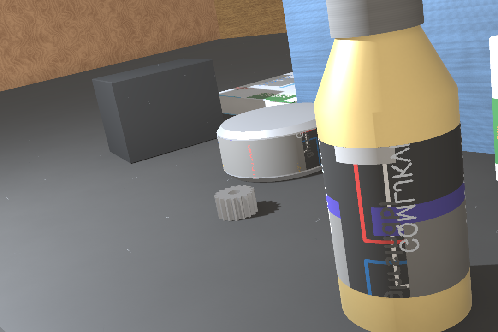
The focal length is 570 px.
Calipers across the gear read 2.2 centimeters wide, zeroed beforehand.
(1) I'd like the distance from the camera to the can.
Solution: about 35.6 centimeters
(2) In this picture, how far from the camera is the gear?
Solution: about 31.3 centimeters
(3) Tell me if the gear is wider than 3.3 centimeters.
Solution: no
